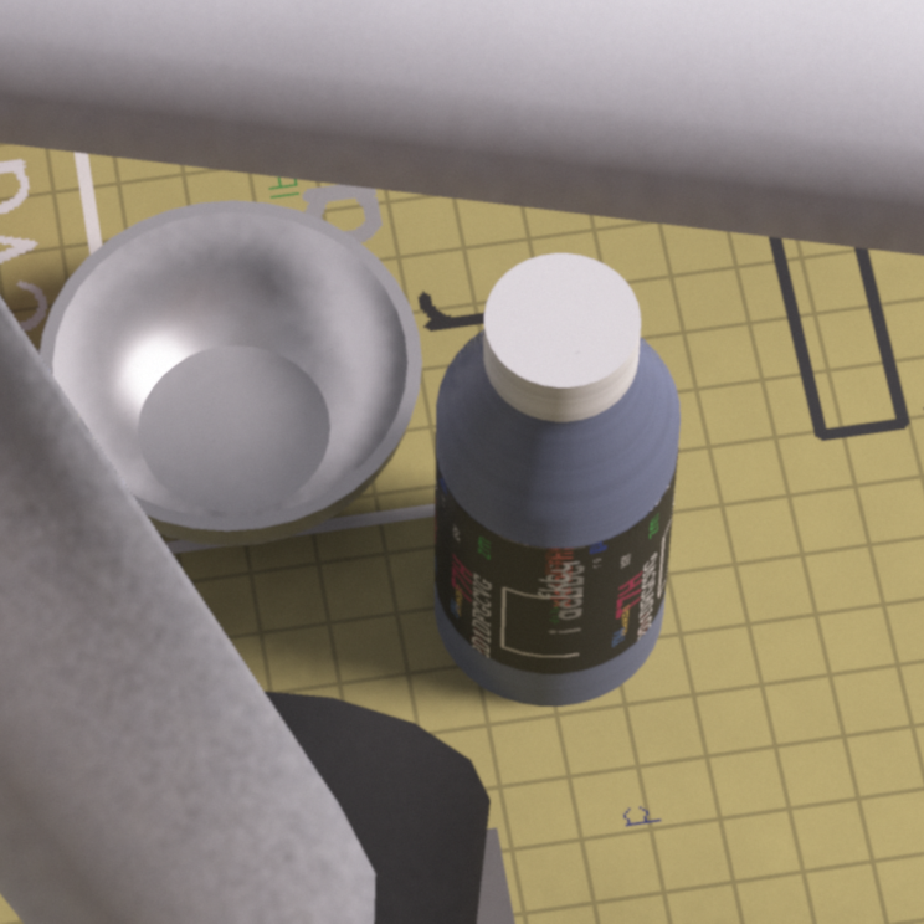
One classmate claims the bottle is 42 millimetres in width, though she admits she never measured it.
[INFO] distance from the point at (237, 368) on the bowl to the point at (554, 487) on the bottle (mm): 131
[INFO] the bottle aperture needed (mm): 47
